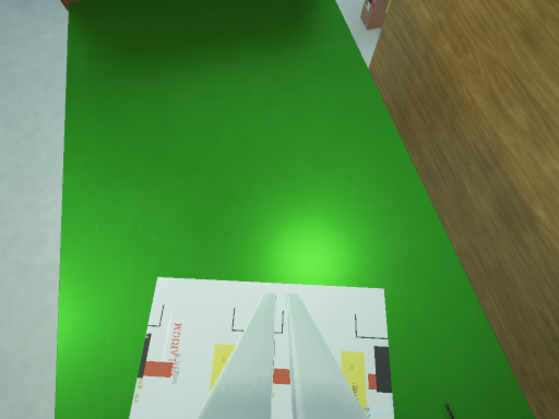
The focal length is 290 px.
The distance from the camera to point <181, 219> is 41.2 centimetres.
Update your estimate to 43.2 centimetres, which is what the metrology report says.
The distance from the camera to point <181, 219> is 43.2 centimetres.
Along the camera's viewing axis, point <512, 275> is 61.5 centimetres out.
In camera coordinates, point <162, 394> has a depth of 35 centimetres.
